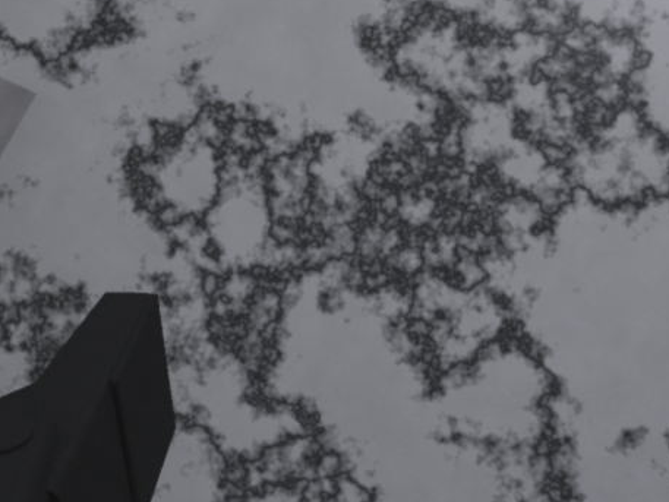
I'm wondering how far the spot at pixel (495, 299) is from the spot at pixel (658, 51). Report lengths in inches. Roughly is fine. 12 inches
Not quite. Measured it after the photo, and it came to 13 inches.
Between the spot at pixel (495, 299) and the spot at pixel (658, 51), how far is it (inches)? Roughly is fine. I get 13 inches.
